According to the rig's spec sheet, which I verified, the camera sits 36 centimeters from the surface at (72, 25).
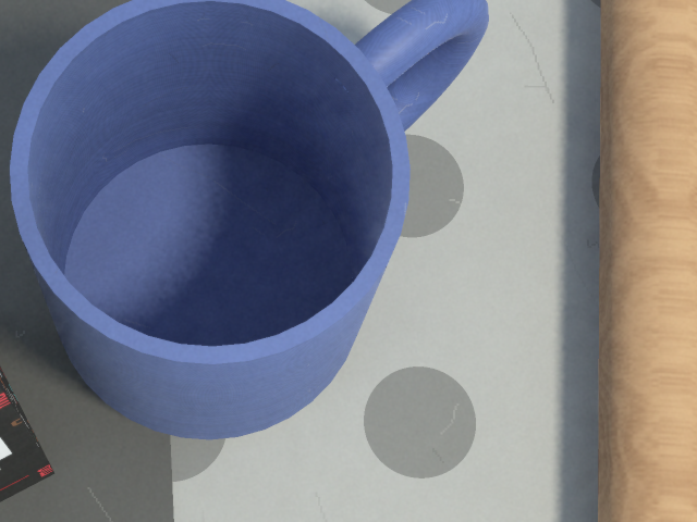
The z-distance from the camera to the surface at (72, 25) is 36 centimeters.
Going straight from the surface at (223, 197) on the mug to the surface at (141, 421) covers 5 centimeters.
